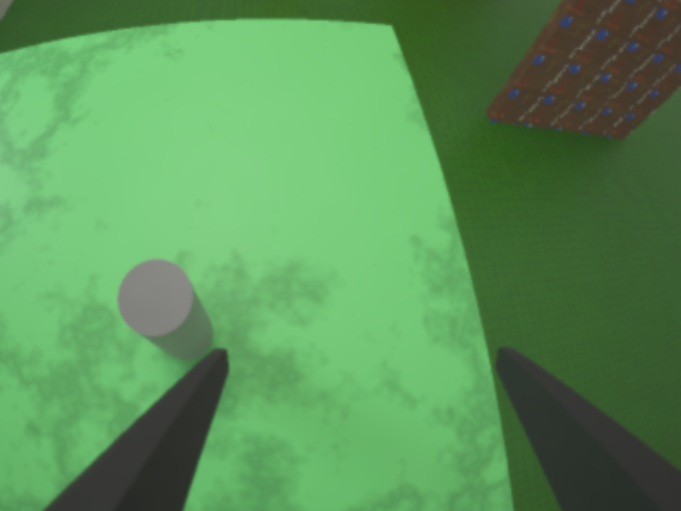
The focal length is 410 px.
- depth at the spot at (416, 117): 12.8 inches.
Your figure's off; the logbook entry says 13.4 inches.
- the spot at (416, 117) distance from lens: 13.4 inches.
